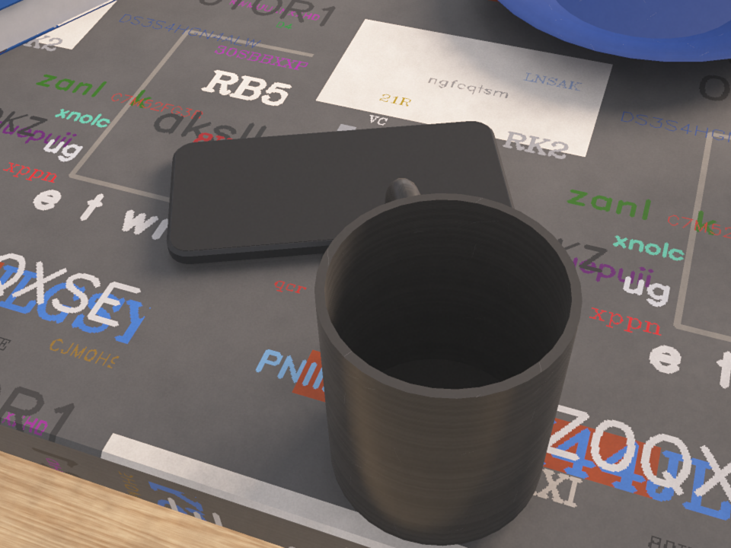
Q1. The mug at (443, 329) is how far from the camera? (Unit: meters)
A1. approx. 0.353 m

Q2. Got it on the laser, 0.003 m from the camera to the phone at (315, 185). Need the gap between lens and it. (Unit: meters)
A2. That 0.003 m doesn't fit this picture. I'd estimate 0.428 m.

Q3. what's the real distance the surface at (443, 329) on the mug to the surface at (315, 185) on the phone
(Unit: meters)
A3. approx. 0.112 m

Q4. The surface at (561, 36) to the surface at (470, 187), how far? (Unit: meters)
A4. approx. 0.113 m

